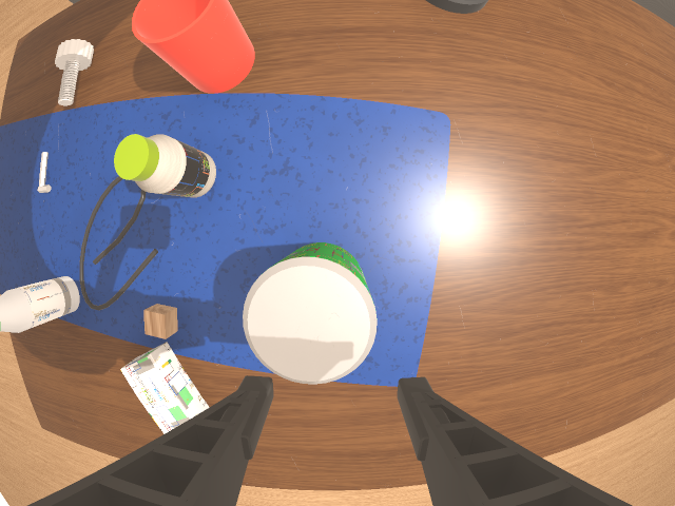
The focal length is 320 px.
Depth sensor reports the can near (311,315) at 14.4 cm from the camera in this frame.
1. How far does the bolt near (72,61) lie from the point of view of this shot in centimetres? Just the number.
19.6
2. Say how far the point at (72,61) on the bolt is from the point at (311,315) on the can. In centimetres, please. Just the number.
33.7
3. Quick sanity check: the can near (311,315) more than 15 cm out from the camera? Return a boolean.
false
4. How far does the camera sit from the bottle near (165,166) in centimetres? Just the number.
16.5
